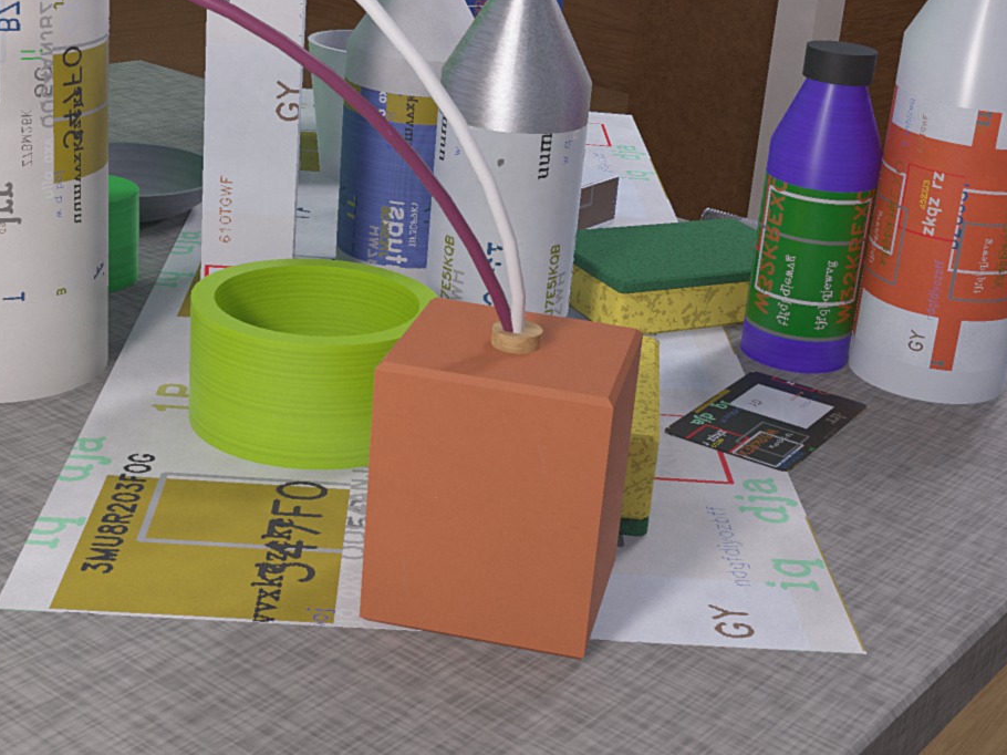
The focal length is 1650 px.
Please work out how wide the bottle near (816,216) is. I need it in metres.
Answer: 0.048
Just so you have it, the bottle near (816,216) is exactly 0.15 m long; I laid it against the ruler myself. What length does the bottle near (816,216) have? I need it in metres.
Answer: 0.15
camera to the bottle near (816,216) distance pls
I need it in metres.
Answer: 0.732
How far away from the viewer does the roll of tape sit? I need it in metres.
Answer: 0.602
